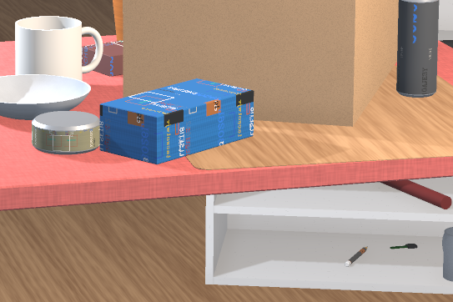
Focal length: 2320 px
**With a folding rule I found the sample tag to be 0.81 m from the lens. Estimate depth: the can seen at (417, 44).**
3.04 m

